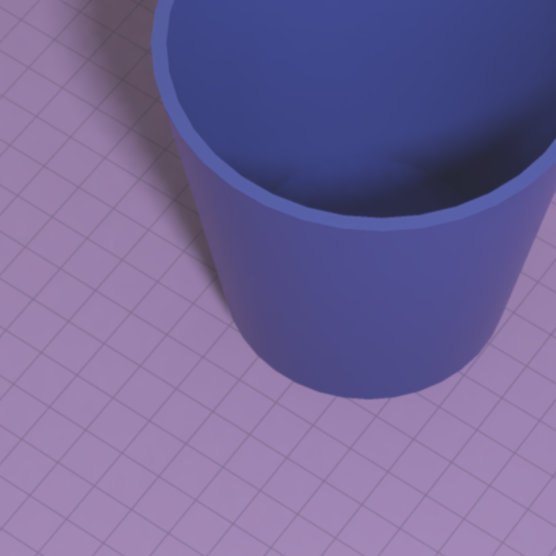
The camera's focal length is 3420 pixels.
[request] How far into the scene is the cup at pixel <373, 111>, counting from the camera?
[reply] roughly 75.9 cm
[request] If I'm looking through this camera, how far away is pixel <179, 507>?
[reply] roughly 72.8 cm
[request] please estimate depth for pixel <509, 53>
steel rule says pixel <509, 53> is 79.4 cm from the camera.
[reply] 79.4 cm
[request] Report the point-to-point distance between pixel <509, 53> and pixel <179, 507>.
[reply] roughly 13.1 cm
